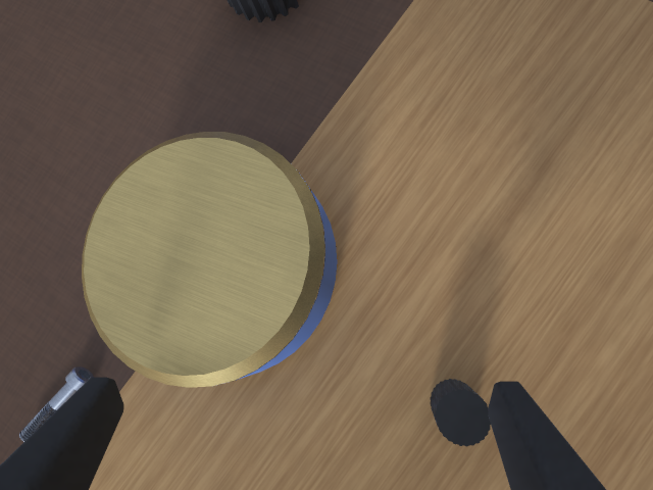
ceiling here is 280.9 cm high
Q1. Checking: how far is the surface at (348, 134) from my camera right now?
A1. 17.4 cm

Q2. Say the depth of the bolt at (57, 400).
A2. 16.8 cm

